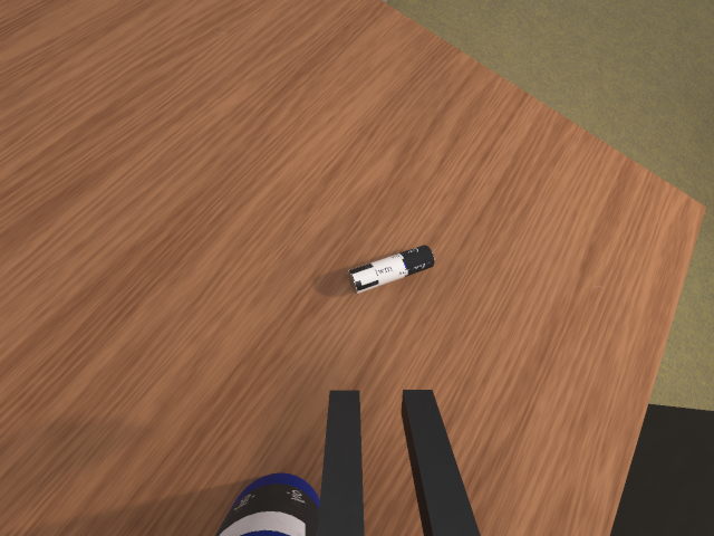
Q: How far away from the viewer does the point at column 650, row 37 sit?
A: 150.5 cm
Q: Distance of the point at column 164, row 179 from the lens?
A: 18.9 cm
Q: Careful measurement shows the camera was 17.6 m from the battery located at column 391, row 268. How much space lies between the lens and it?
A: 17.6 m can't be right. It looks like about 17.6 cm.
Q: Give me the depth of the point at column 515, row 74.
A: 130.1 cm
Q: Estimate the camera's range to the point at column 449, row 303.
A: 19 cm
